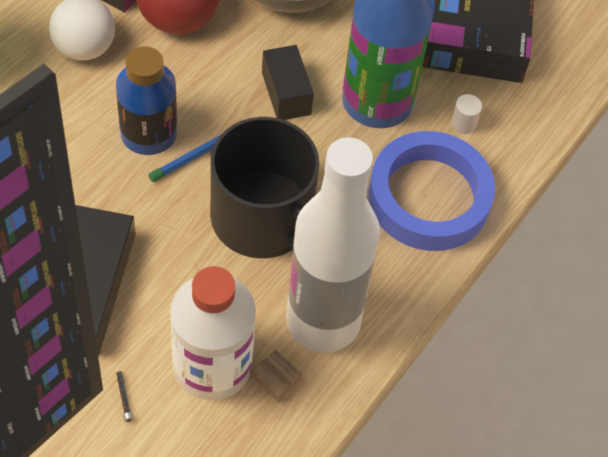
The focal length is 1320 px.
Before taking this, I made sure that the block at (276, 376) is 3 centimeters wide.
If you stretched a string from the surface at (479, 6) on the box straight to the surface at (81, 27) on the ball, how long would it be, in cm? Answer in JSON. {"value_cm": 33.7}
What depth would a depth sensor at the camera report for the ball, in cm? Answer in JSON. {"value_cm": 106.8}
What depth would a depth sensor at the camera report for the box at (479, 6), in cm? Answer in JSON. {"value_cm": 113.6}
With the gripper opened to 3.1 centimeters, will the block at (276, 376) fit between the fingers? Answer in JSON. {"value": true}
